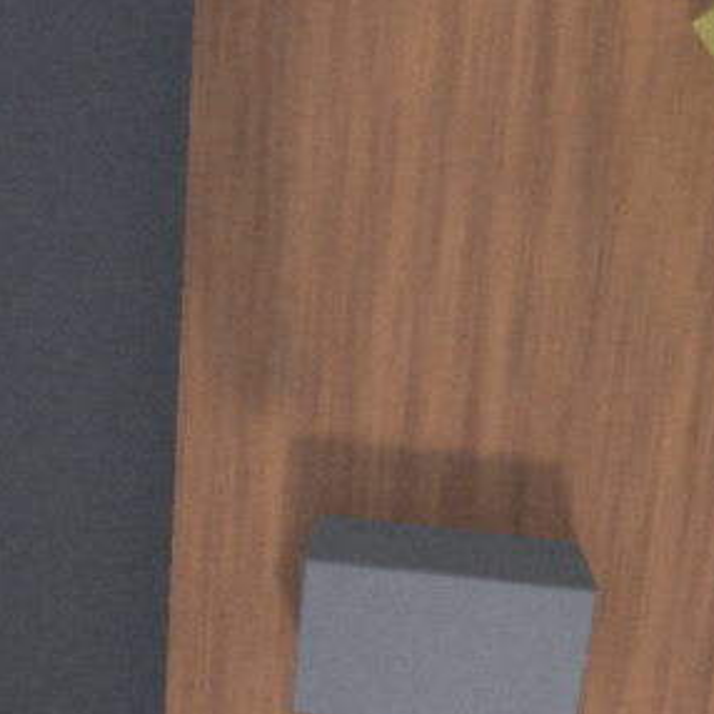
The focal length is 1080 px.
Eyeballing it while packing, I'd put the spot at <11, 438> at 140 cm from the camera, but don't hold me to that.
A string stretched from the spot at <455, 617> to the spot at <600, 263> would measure 7 cm.
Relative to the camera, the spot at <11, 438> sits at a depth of 114 cm.
